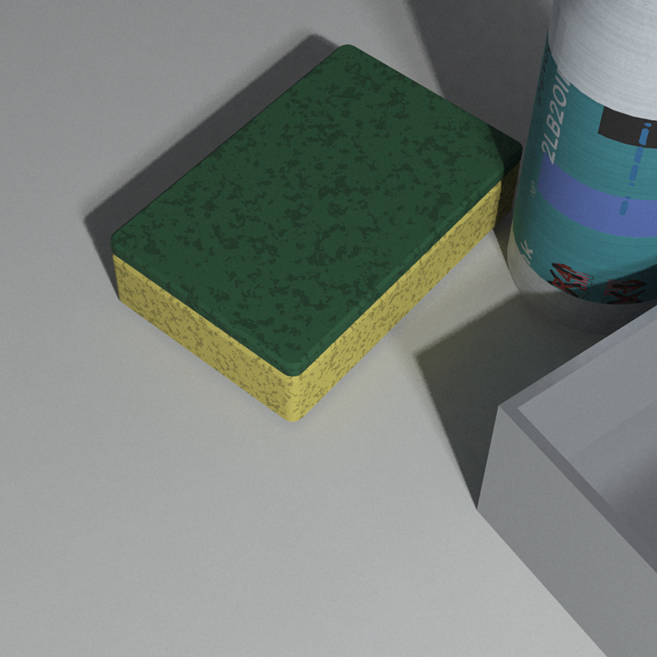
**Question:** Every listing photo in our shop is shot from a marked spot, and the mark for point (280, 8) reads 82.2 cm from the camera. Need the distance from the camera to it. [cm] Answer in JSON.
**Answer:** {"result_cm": 82.2}

